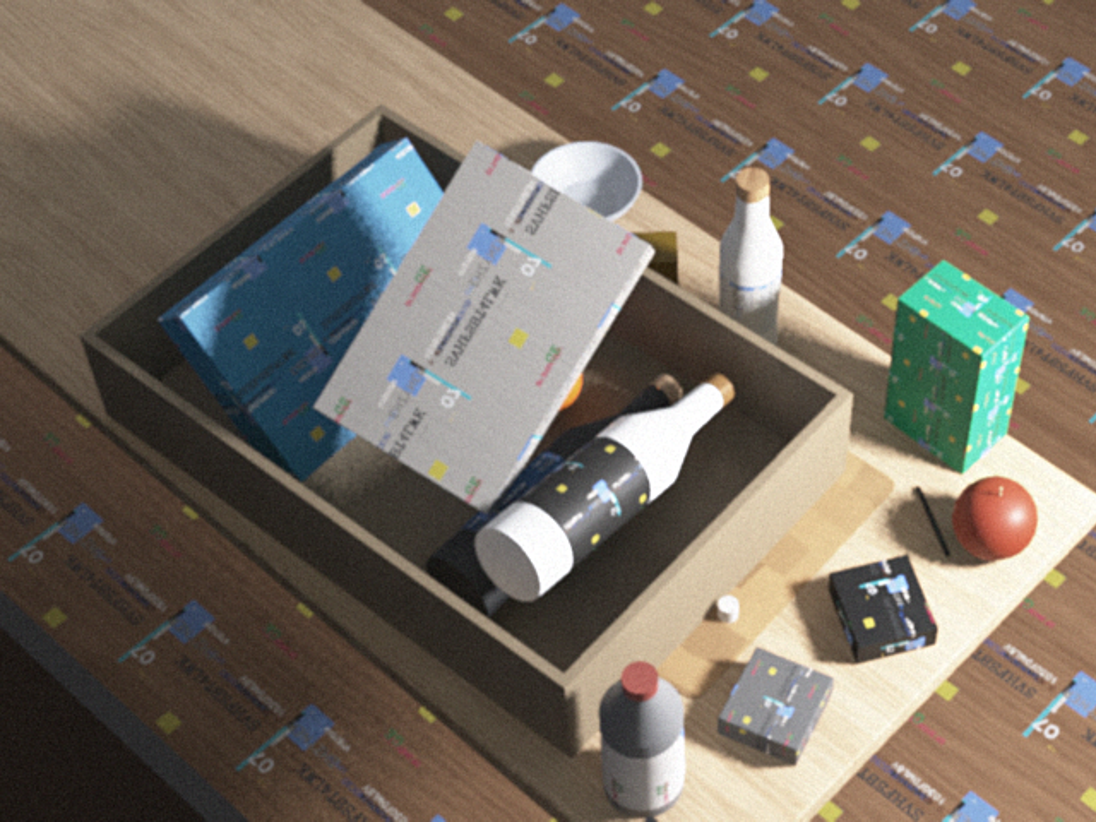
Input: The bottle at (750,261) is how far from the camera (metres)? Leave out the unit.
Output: 2.01
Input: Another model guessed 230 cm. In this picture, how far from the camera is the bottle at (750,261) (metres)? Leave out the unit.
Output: 2.01
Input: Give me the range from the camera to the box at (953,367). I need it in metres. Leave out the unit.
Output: 1.94
